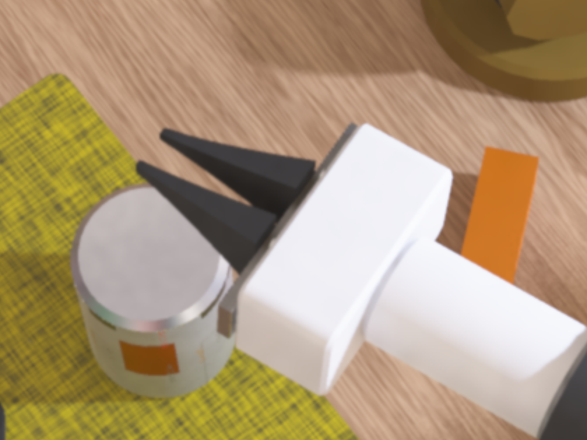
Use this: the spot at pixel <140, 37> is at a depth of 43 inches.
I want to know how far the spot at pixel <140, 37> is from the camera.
43 inches
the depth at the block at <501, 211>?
Approximately 40.7 inches
